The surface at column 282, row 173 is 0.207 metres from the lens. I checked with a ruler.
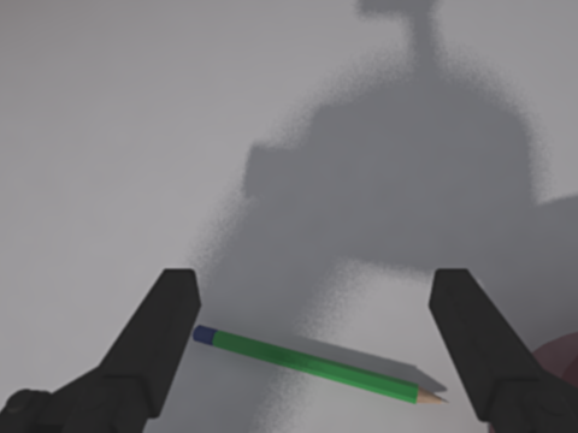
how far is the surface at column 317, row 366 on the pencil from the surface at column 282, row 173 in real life Straight line: 0.105 metres.
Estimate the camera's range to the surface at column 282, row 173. That's 0.207 metres.
